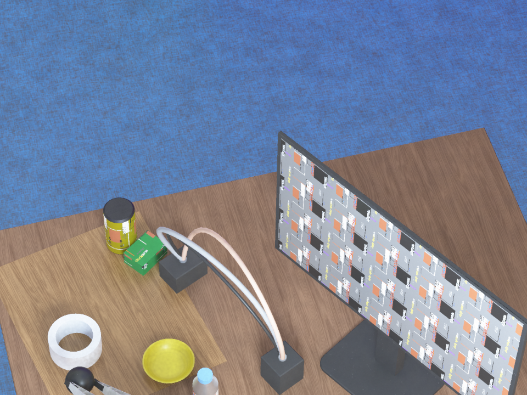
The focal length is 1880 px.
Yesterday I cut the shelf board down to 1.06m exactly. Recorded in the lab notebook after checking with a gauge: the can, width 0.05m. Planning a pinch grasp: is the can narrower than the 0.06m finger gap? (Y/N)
Y

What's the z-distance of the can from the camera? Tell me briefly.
The depth is 3m.

